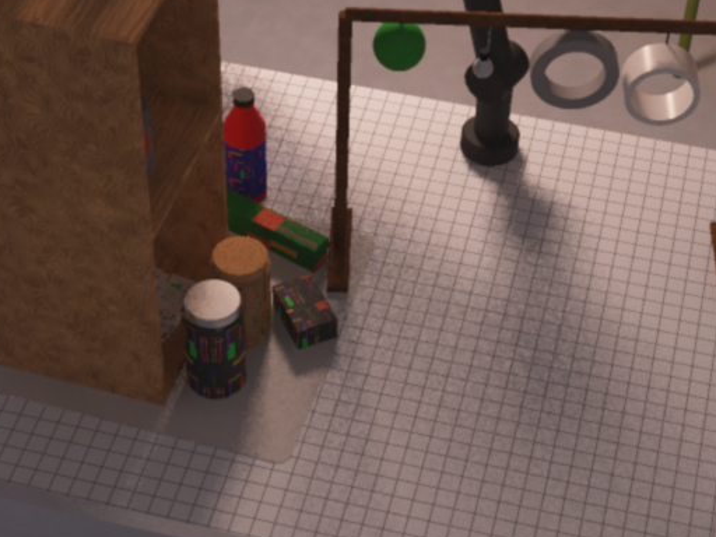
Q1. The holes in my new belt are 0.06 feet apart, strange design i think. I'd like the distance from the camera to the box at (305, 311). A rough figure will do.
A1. About 8 feet.

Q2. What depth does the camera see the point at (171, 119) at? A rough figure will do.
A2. About 7 feet.

